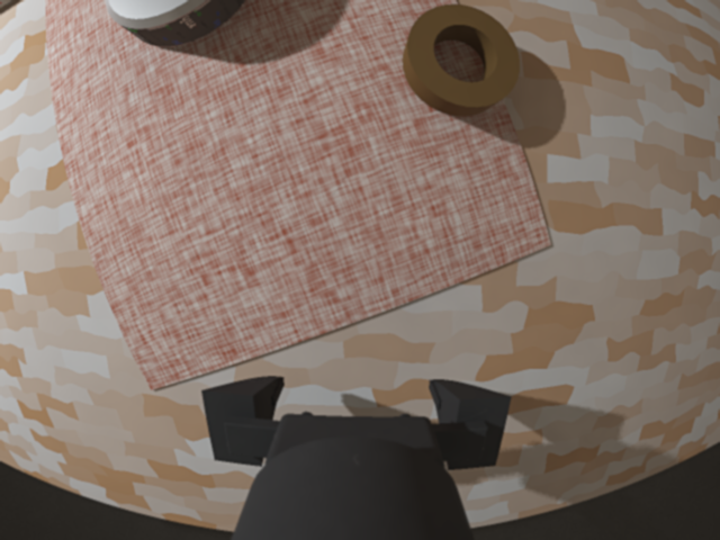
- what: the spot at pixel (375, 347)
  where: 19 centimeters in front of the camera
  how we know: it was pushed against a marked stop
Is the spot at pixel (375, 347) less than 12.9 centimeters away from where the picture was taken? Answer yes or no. No
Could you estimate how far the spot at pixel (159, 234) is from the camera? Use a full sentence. The range from the camera to the spot at pixel (159, 234) is 17.7 centimeters.
